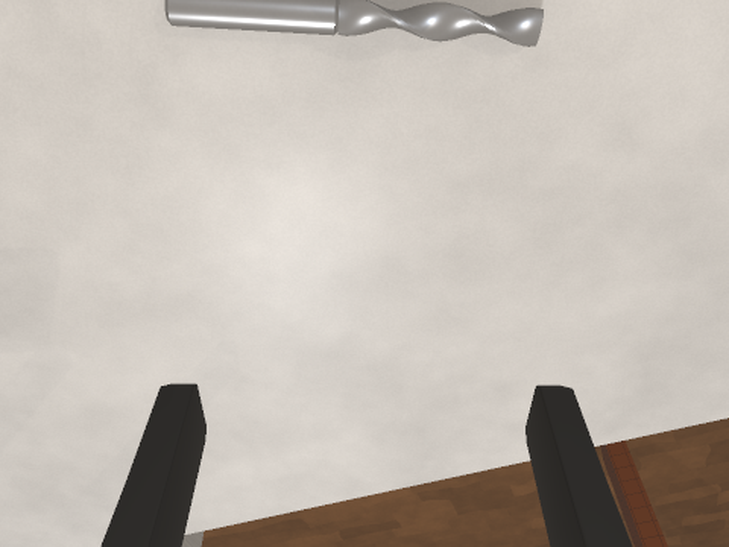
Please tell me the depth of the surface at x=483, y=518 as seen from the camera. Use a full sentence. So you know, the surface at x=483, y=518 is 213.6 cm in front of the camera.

The camera sees the surface at x=483, y=518 at a depth of 213.6 cm.

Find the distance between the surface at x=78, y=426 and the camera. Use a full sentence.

The range from the camera to the surface at x=78, y=426 is 29.3 cm.

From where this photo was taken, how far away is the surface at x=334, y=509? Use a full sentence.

In camera coordinates, the surface at x=334, y=509 has a depth of 207.3 cm.

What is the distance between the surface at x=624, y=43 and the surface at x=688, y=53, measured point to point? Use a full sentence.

The 3D distance between the surface at x=624, y=43 and the surface at x=688, y=53 comes to 2 cm.

